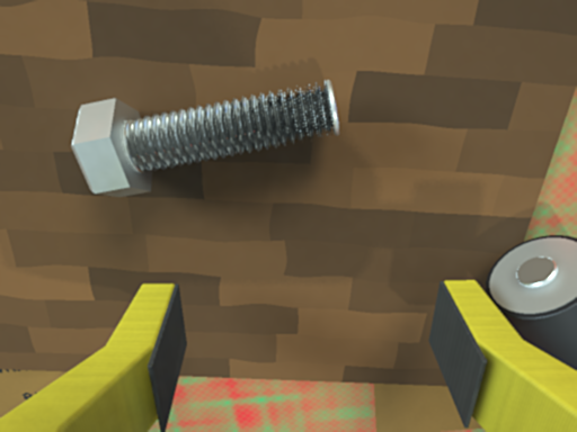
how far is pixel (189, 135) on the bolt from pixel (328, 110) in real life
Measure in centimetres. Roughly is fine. 3 centimetres
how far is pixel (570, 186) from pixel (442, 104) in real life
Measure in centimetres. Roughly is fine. 4 centimetres
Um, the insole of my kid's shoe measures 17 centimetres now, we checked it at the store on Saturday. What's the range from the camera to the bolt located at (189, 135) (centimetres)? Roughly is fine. 9 centimetres
